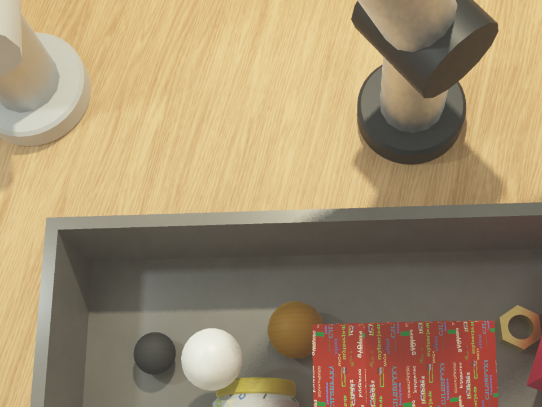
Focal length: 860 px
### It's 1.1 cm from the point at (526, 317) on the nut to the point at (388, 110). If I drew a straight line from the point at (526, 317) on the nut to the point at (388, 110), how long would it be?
1.1 cm can't be right. It looks like about 25.2 cm.

